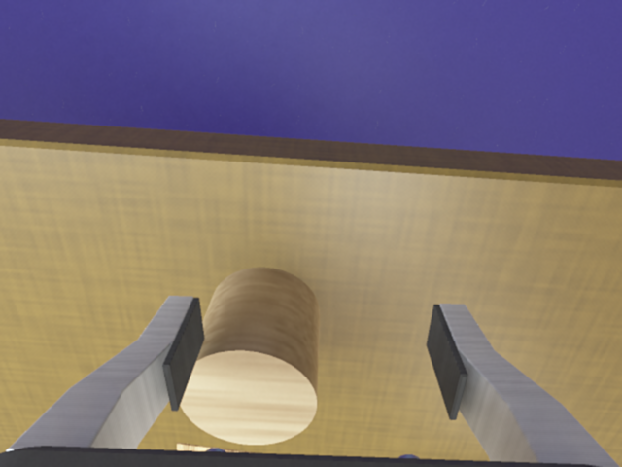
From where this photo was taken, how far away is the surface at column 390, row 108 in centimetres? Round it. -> Around 93 centimetres
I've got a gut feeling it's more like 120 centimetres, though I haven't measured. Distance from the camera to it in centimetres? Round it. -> Around 93 centimetres
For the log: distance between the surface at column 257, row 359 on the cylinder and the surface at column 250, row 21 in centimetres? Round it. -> Around 87 centimetres
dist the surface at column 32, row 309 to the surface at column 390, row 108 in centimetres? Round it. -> Around 86 centimetres
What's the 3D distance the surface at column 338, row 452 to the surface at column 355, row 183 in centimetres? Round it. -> Around 17 centimetres
